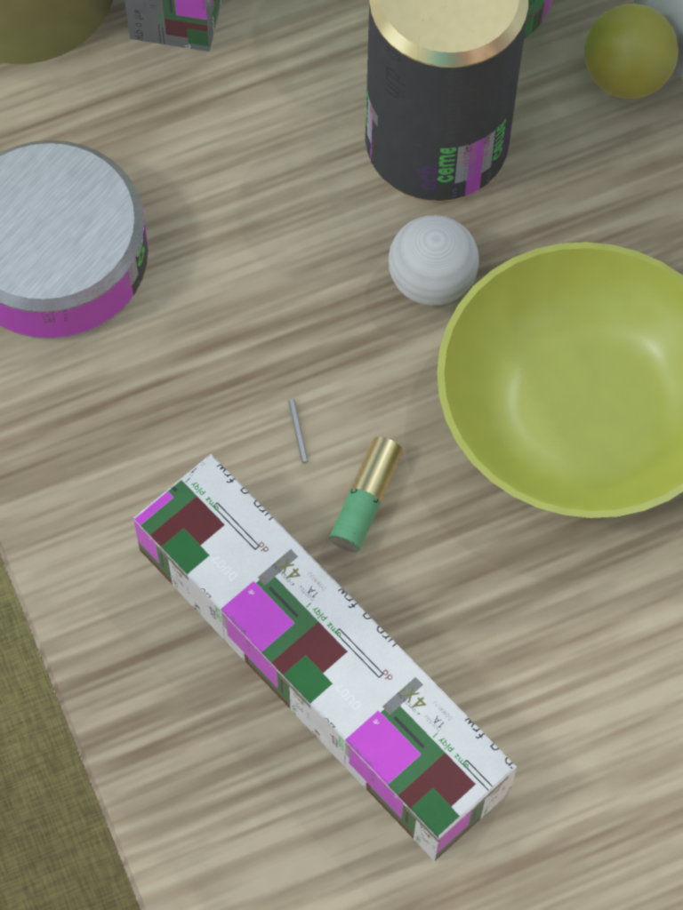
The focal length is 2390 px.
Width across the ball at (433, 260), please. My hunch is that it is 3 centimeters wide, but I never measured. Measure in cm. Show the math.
Distance: about 104.5 cm
Edge pixels: (389, 260), (478, 260)
Span in the image = 478 - 389 = 89 px
Physical span = distance * span in the image / focal length = 104.5 * 89 / 2390 = 3.9 cm
